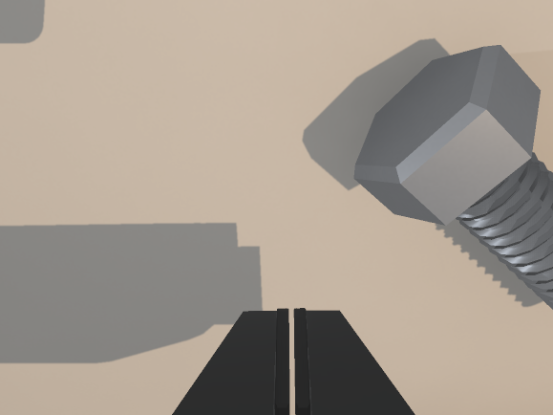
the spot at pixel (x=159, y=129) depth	12.3 cm
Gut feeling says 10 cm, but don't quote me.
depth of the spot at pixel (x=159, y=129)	12.3 cm
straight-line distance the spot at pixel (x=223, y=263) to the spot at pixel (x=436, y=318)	6 cm
